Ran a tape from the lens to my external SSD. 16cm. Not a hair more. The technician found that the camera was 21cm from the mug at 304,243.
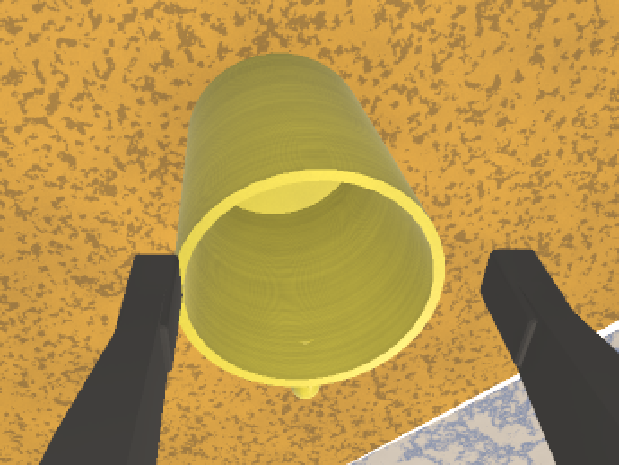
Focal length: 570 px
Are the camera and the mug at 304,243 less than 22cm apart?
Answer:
Yes
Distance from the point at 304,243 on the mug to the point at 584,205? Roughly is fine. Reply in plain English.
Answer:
Straight line: 13cm.
